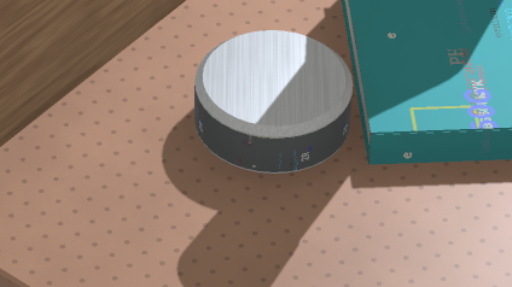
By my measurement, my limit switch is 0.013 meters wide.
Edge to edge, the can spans 0.08 meters.
